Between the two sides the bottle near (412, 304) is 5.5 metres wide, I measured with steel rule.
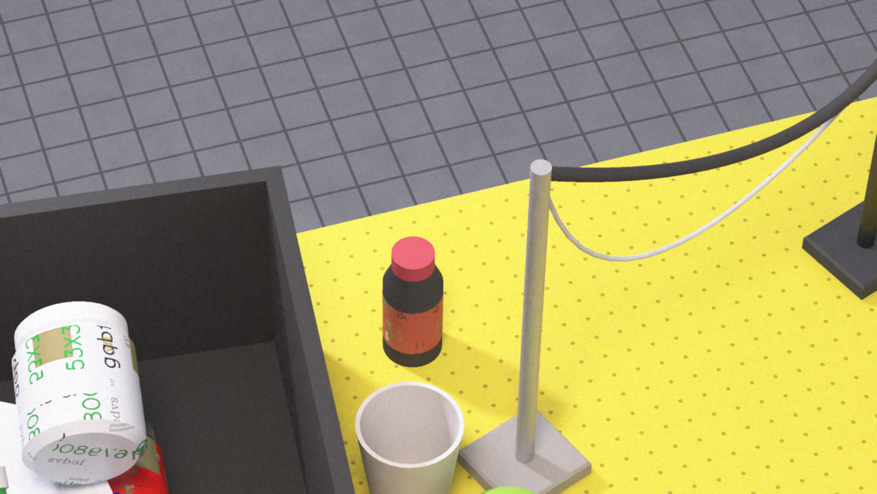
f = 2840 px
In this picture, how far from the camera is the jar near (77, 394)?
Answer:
The jar near (77, 394) sits about 1.75 metres away.
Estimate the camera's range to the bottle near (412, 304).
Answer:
Somewhere near 1.95 metres.
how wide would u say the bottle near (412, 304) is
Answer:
About 0.04 metres, going by the photo. Is 5.5 metres a typo?
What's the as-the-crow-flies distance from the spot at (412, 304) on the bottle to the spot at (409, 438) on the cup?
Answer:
~0.1 metres
